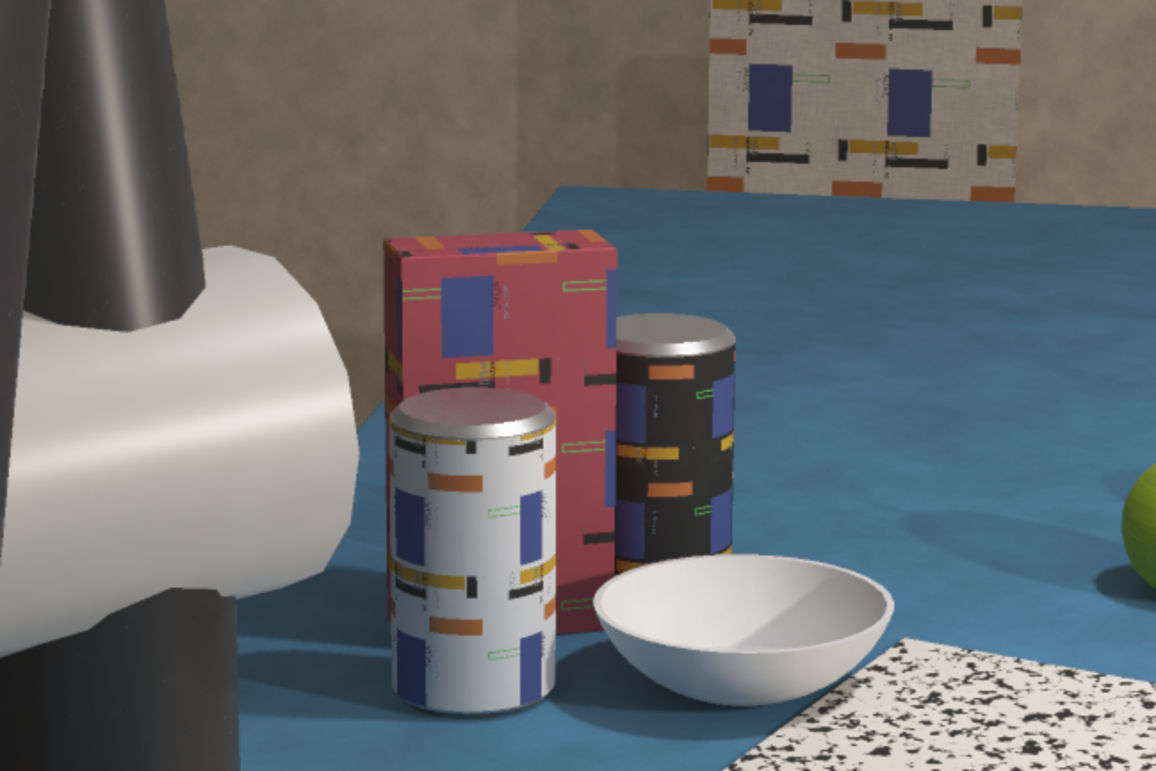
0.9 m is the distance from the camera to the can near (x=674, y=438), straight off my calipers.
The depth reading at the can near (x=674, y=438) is 0.9 m.
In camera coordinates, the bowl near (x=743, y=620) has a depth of 0.9 m.
